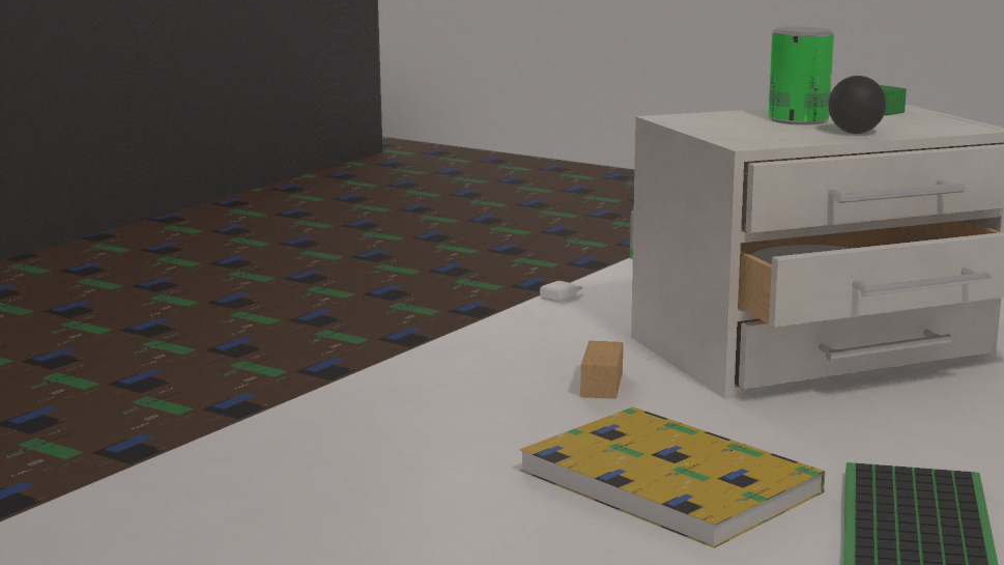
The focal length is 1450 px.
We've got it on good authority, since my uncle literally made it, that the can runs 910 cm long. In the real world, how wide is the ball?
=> 6 cm
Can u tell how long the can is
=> It looks closer to 11 cm, so I'd double-check that 910 cm.
